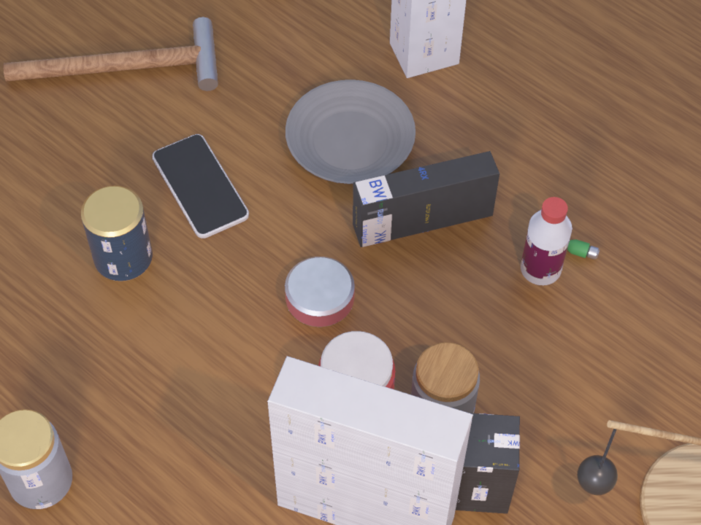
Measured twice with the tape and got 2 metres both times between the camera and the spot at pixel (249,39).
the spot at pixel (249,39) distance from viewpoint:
2 metres
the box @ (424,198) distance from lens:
1.76 metres
